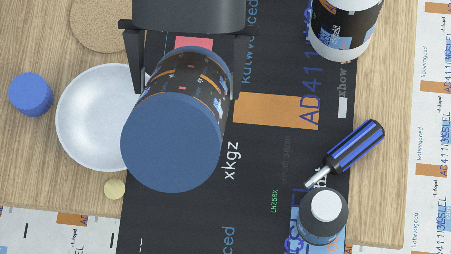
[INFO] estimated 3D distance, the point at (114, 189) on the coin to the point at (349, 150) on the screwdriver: 11 inches
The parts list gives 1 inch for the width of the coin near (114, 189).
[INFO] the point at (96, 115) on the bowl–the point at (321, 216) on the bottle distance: 12 inches
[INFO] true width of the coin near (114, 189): 1 inch
